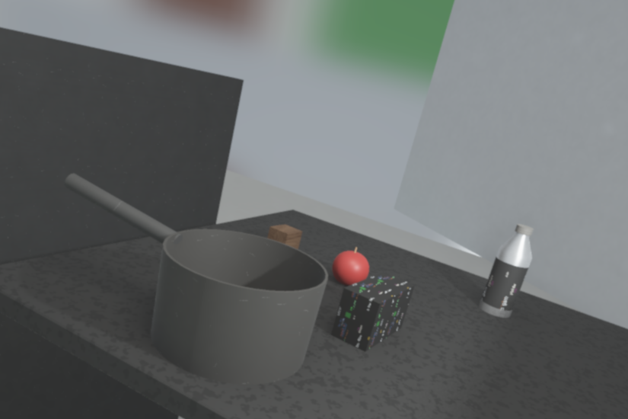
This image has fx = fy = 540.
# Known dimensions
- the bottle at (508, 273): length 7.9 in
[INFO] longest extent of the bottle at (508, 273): 7.9 in
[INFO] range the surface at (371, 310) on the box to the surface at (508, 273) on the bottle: 17.7 in
